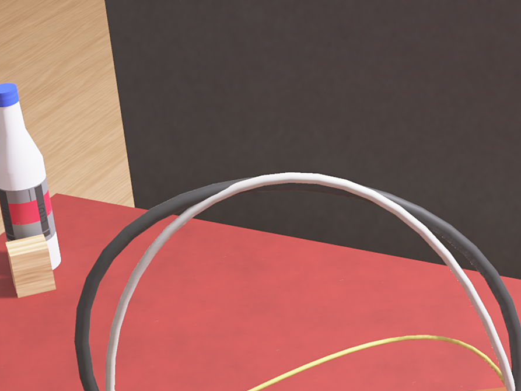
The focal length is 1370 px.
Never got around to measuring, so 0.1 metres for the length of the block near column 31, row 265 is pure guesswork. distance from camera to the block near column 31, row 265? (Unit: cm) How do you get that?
Actual span ≈ 6.6 cm
Edge pixels: (25, 238), (36, 293)
Span in pixels = √((36 − 25)² + (293 − 238)²) = 56 px
Depth = focal length × actual span / span in pixels = 1370 × 6.6 / 56 = 161.5 cm
